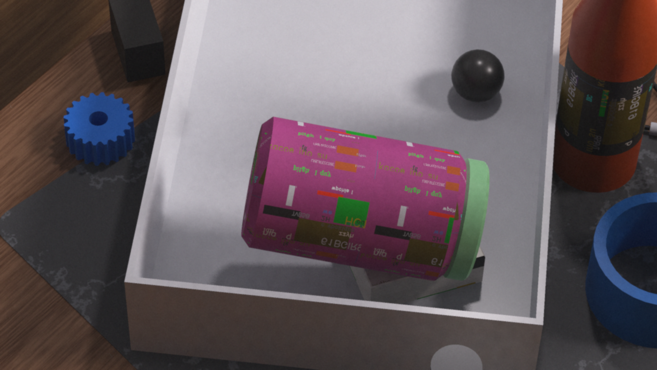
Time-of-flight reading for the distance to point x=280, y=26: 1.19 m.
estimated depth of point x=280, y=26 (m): 1.19
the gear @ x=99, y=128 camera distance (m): 1.12
